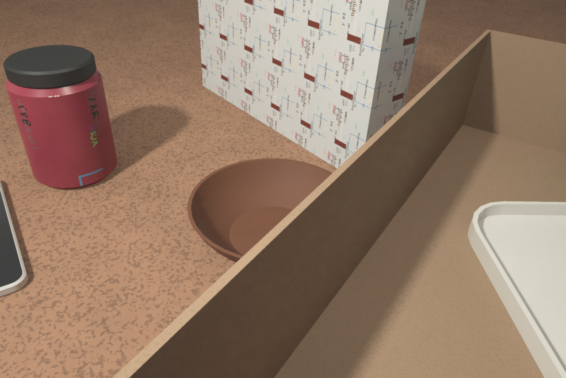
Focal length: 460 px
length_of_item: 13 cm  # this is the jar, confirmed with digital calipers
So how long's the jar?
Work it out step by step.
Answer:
Actual size ≈ 13.0 cm (given)
There's nothing to calculate: the length is 13.0 cm.
